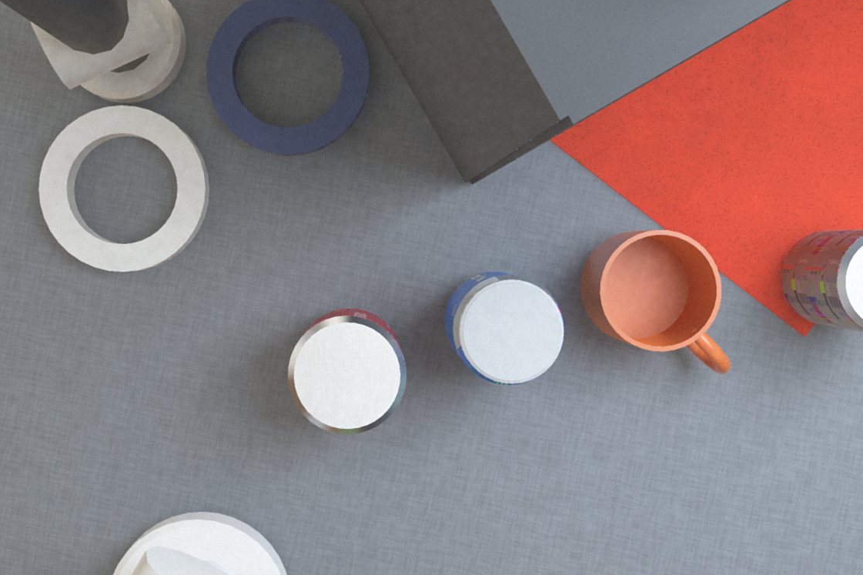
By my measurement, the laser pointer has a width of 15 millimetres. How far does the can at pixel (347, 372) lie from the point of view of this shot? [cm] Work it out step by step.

True size ≈ 7.4 cm
Edges: (289, 389), (403, 354)
Apparent size = √((403 - 289)² + (389 - 354)²) = 119 px
Focal length ≈ 1360 px
Distance = focal length · true size / apparent size = 1360 · 7.4 / 119 = 84.6 cm
